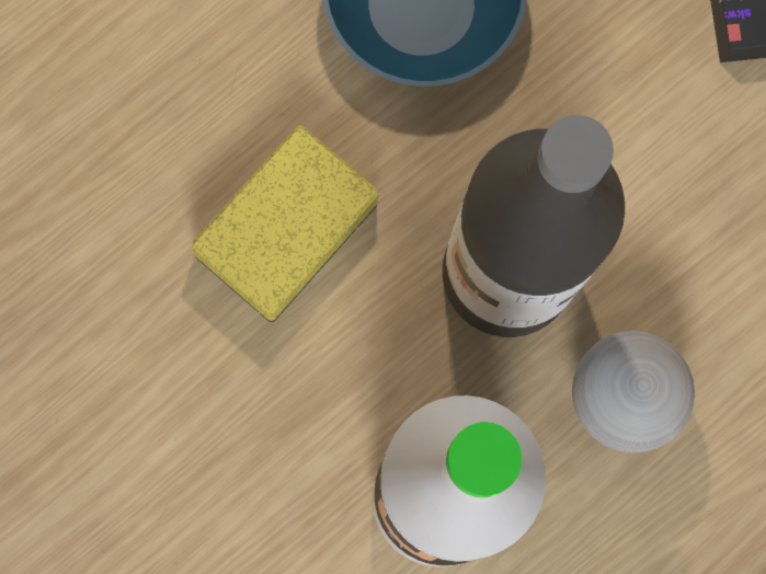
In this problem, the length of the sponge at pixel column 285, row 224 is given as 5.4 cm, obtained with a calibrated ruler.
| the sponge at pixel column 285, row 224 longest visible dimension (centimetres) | 5.4 |
